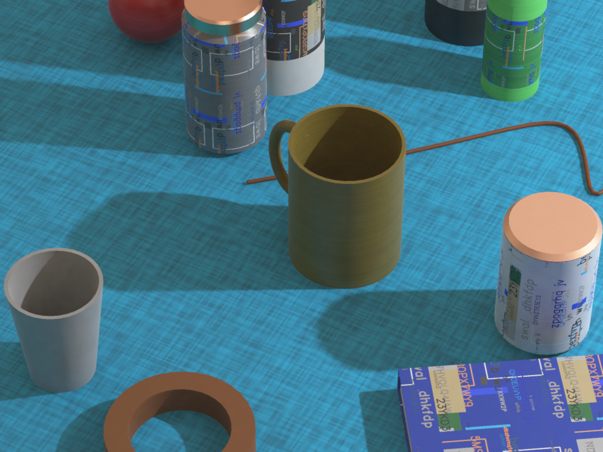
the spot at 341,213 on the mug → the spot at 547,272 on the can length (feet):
0.6
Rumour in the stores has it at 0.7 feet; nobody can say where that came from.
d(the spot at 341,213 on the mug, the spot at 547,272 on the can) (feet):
0.6
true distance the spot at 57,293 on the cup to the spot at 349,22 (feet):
1.5
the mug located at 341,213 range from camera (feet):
5.7
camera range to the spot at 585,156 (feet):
6.2
